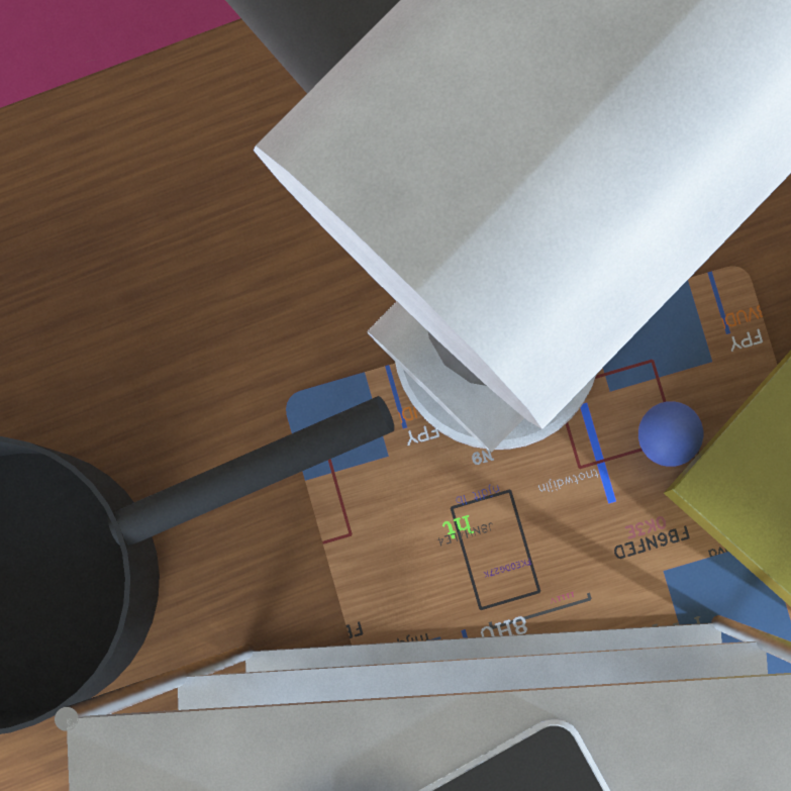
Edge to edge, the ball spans 3.8 cm.
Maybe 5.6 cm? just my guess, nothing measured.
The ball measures 3.8 cm across.
